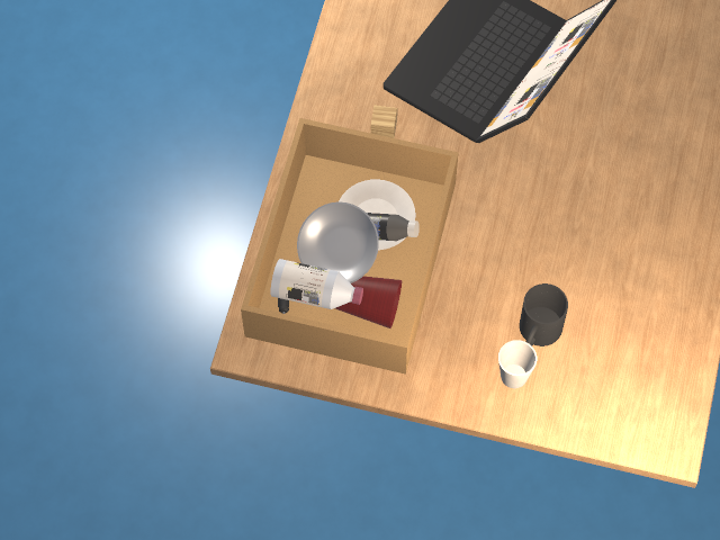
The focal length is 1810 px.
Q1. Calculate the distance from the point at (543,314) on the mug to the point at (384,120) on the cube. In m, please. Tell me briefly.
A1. Approximately 0.48 meters.

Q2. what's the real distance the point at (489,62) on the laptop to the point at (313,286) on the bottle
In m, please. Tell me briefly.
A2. Straight line: 0.65 meters.

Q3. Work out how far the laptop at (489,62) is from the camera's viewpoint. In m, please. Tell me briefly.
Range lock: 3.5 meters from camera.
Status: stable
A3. That's given as 3.5 meters.

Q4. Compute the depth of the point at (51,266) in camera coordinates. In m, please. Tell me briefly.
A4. The depth is 4.35 meters.

